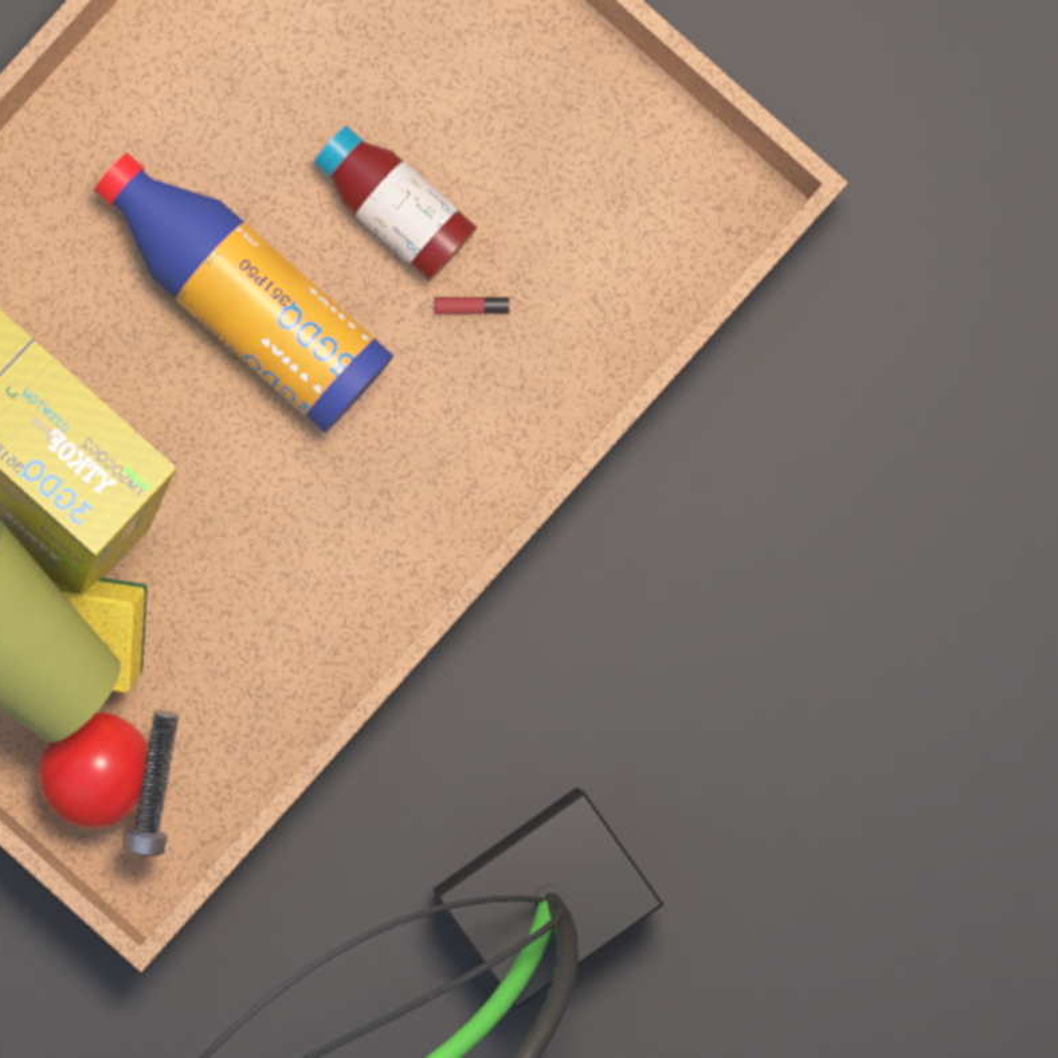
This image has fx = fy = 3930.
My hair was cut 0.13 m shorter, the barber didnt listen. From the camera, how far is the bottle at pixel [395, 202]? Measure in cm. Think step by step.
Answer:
Physical size ≈ 4.2 cm
Opposite edges: (366, 226), (415, 172)
Size in the image = sqrt((415 - 366)^2 + (226 - 172)^2) = 73 px
Depth = focal length * physical size / size in the image = 3930 * 4.2 / 73 = 226.1 cm
